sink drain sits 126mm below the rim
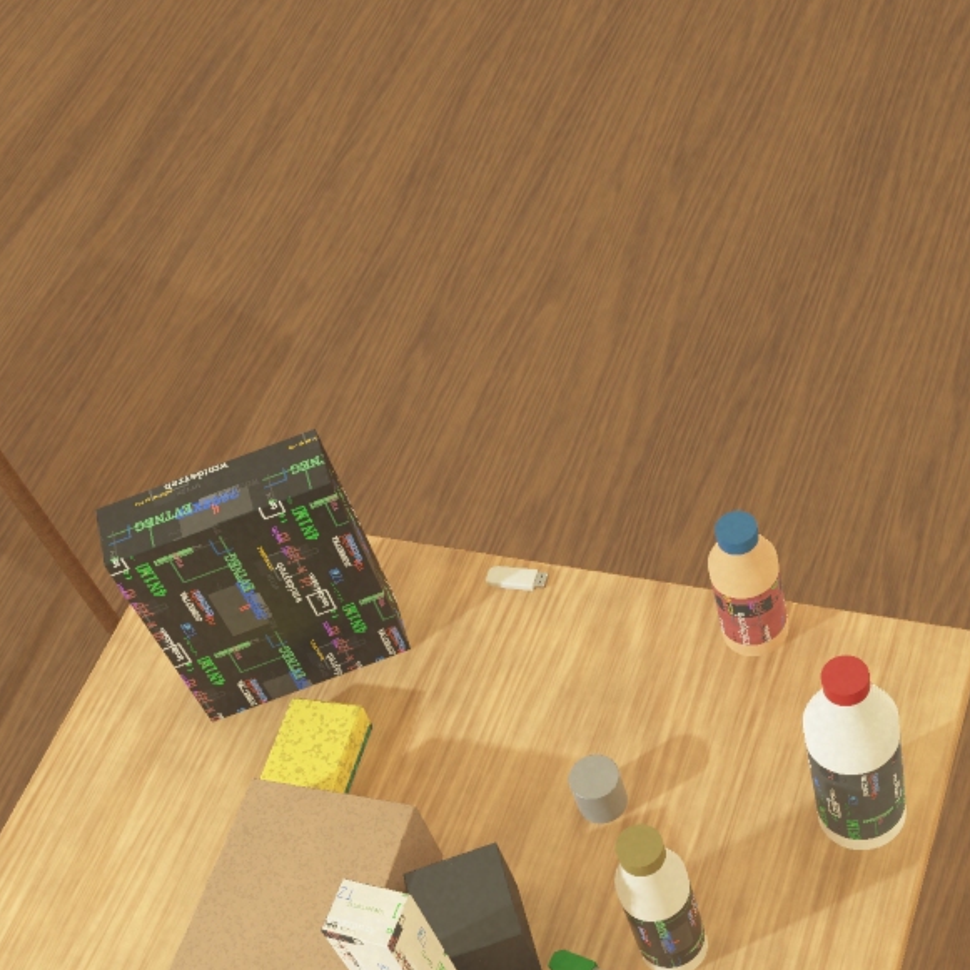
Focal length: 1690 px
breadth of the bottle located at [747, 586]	49mm.
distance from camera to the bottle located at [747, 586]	1217mm.
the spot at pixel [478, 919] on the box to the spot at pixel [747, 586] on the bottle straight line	306mm.
